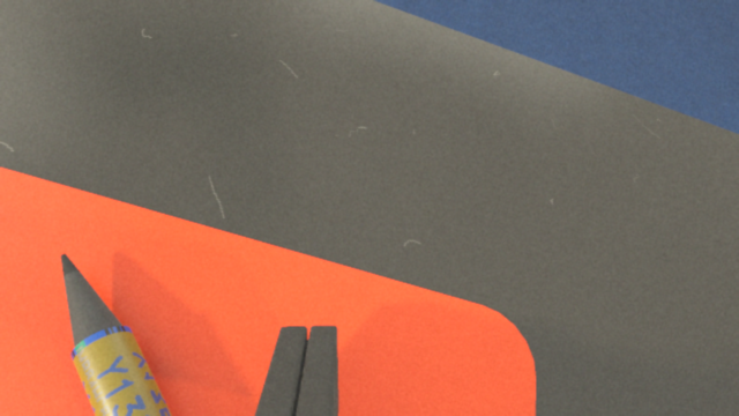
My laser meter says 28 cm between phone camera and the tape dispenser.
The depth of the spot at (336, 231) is 14 cm.
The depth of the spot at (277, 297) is 12 cm.
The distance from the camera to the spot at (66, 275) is 11 cm.
